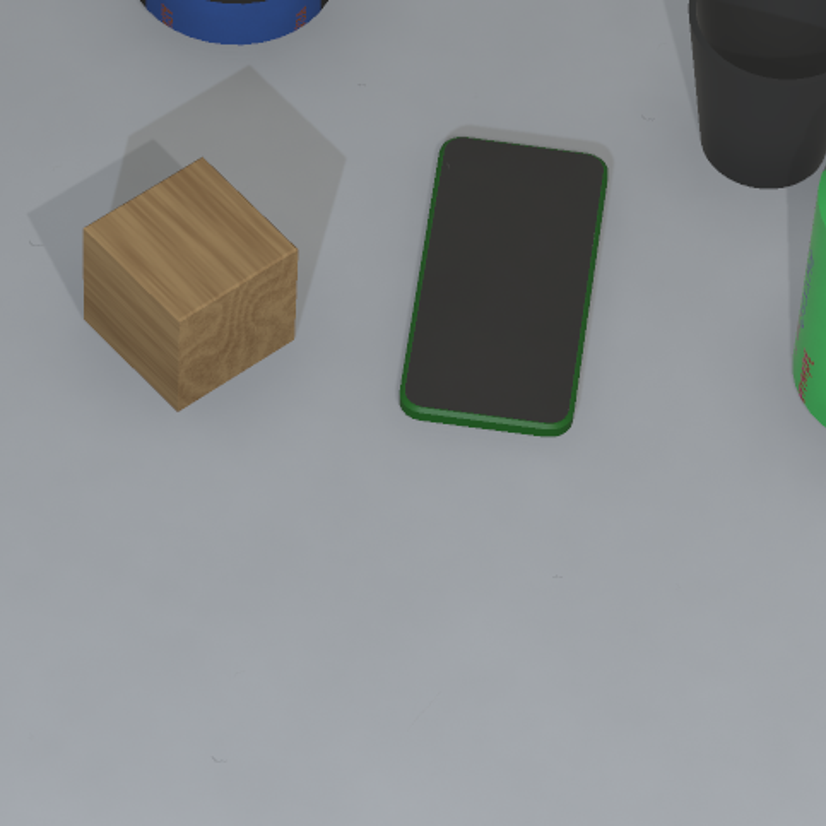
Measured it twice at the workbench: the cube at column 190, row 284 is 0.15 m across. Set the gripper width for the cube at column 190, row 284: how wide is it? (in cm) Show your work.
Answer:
Actual size = 15.0 cm (your figure)
There's nothing to calculate: the width is 15.0 cm.
